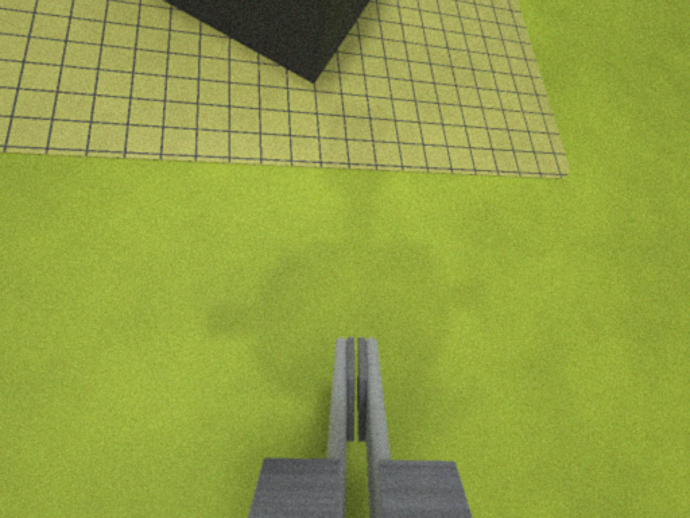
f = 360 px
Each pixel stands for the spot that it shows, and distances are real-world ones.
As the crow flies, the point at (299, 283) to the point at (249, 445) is 2.8 inches.
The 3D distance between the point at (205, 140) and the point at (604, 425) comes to 9.9 inches.
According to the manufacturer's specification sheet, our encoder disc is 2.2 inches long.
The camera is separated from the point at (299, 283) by 6.8 inches.
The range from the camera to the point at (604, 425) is 7.3 inches.
